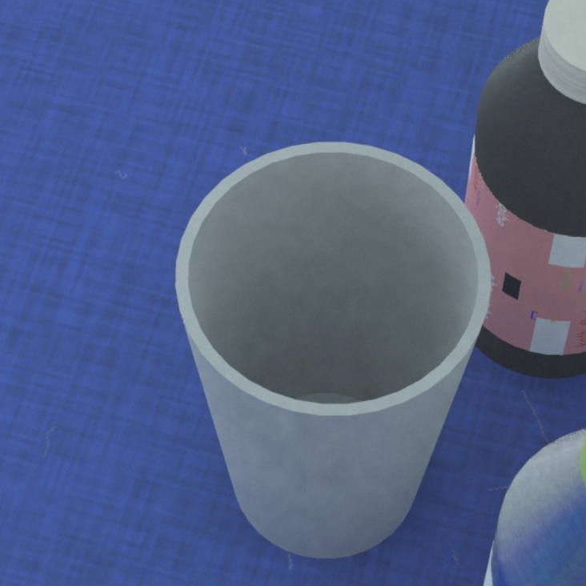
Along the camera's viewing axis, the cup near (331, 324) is 0.59m out.
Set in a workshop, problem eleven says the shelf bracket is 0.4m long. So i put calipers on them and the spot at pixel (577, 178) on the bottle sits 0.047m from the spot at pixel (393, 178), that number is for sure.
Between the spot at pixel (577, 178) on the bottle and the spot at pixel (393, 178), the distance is 0.047m.
